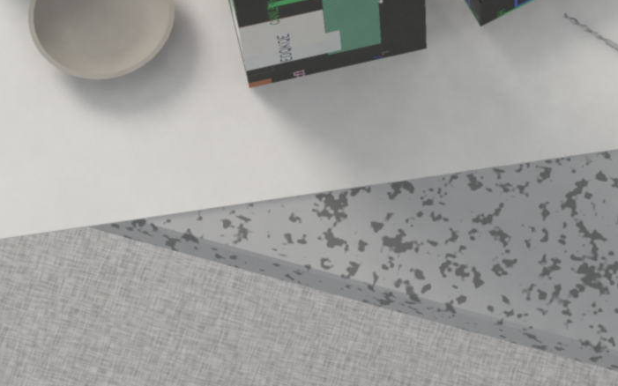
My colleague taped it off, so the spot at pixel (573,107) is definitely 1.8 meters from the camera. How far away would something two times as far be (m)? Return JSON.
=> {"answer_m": 3.6}
